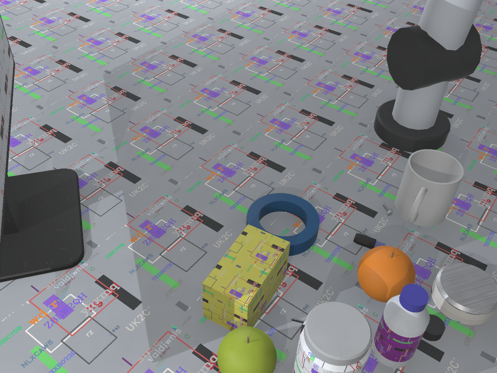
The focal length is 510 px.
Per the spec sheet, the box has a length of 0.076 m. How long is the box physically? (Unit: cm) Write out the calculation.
True size ≈ 7.6 cm, as given
There's nothing to calculate: the length is 7.6 cm.
